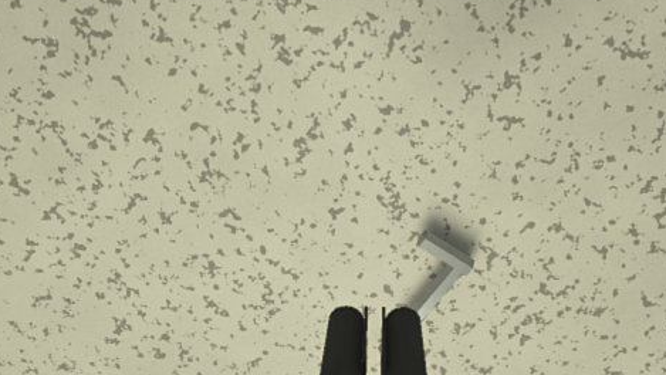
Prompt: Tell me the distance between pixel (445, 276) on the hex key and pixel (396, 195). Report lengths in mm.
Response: Roughly 28 millimetres.

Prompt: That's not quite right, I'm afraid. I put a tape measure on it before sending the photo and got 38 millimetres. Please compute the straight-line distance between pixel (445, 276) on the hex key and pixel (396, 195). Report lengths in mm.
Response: 38 millimetres.

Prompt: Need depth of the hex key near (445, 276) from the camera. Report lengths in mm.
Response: Roughly 206 millimetres.

